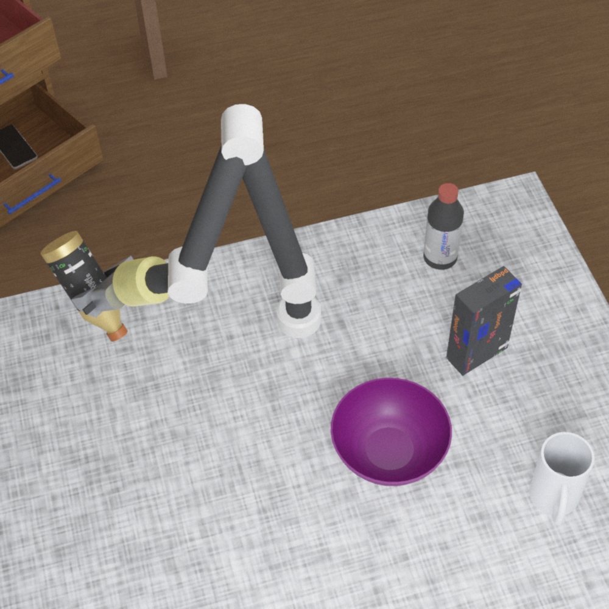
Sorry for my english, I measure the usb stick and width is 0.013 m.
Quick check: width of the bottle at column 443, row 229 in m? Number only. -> 0.05
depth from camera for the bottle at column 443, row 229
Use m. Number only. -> 1.78
